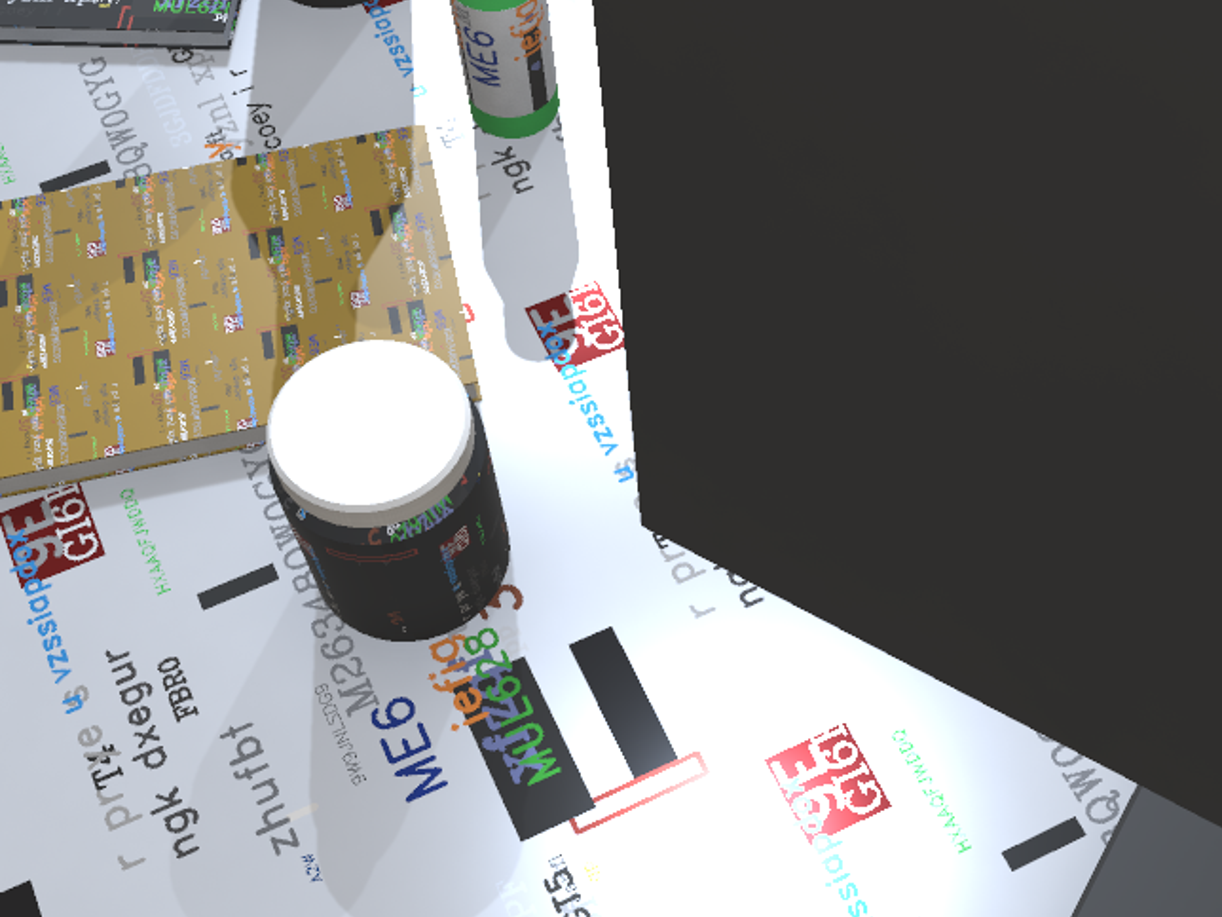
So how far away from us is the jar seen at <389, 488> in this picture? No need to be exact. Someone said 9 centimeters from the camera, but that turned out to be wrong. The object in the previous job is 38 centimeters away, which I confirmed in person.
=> 63 centimeters.
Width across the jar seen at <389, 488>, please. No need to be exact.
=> 8 centimeters.
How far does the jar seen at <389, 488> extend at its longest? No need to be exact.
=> 12 centimeters.
